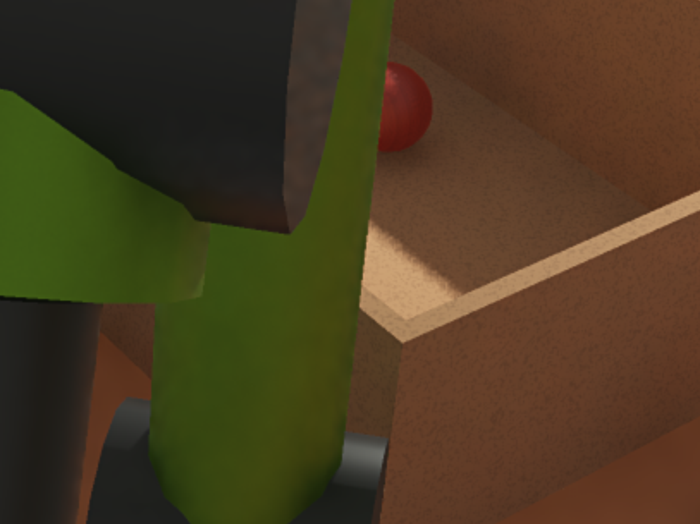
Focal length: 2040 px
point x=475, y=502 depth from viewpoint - 1121 mm
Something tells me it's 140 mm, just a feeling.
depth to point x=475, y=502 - 1121 mm
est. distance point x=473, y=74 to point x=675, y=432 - 387 mm
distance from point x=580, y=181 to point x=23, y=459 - 1086 mm
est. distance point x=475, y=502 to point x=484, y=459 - 31 mm
